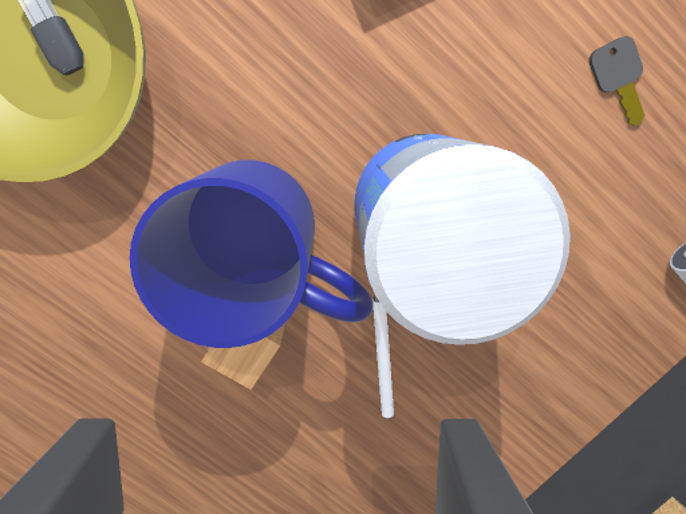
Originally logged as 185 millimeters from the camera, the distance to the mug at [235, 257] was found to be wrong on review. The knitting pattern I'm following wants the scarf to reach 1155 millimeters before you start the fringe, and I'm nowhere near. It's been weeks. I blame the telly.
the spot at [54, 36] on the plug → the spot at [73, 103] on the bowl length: 33 millimeters
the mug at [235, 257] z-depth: 299 millimeters
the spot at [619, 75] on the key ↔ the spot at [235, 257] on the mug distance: 224 millimeters
